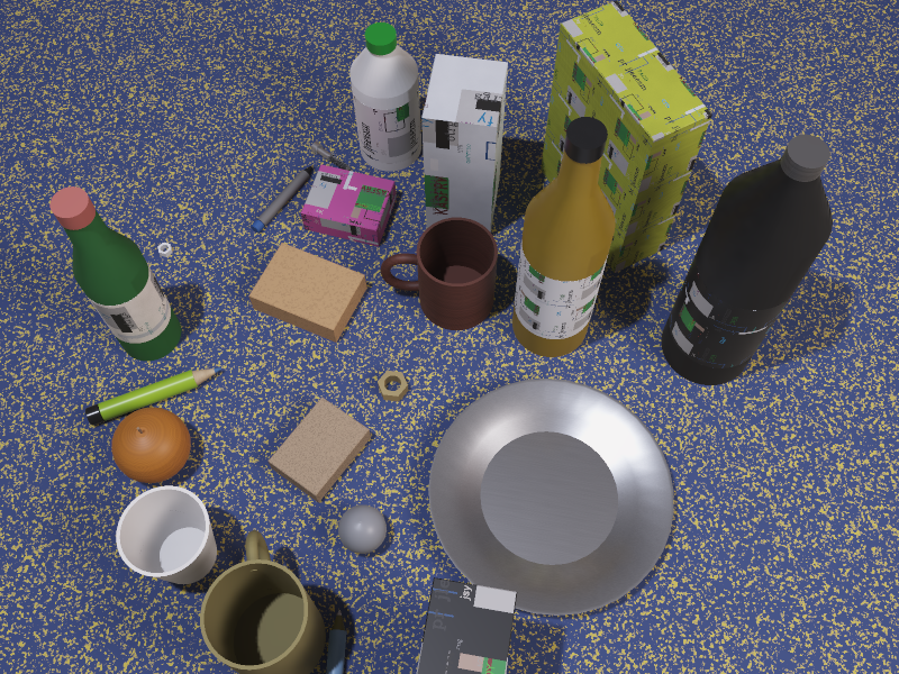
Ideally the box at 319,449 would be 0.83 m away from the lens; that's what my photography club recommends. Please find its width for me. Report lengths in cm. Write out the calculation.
Depth ~ 88.4 cm
Opposite edges: (292, 482), (346, 415)
Apparent span = sqrt((346 - 292)**2 + (482 - 415)**2) = 86 px
Focal length ~ 960 px
Real span = depth * apparent span / focal length = 88.4 * 86 / 960 = 7.9 cm
